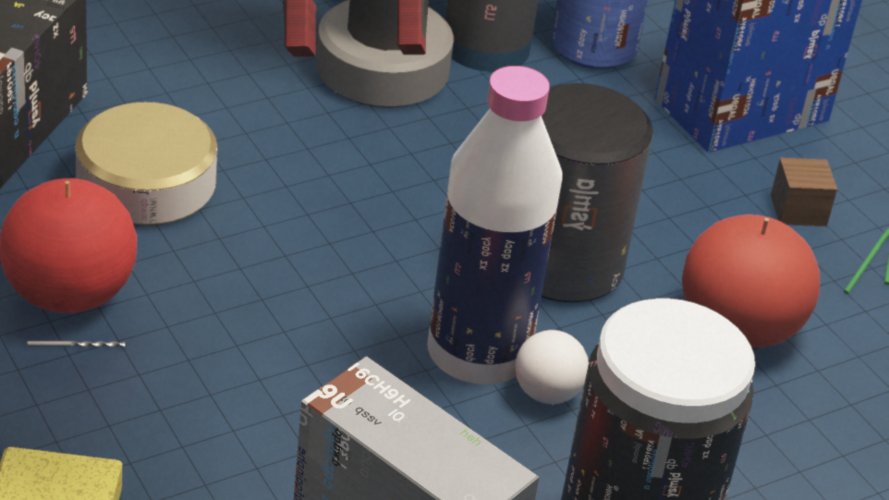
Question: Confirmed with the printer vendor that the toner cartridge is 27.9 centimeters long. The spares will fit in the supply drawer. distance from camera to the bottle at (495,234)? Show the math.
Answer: Physical span ≈ 5.7 cm
Endpoints: (444, 217), (552, 232)
Span in the image = √((552 − 444)² + (232 − 217)²) = 109 px
Focal length ≈ 1970 px
Distance = focal length × physical span ÷ span in the image = 1970 × 5.7 ÷ 109 = 103.0 cm
